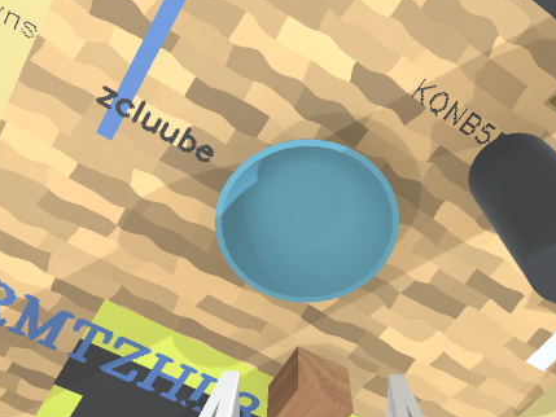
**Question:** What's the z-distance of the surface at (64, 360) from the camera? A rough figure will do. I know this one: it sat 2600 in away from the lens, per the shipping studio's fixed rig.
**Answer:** About 13 in, going by the photo. Is 2600 in a typo?

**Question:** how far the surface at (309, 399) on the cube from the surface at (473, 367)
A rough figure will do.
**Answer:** Close to 4 in.

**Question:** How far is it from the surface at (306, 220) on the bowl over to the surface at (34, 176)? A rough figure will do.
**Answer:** 5 in

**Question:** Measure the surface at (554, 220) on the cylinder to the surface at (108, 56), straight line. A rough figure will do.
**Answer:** My estimate is 8 in.

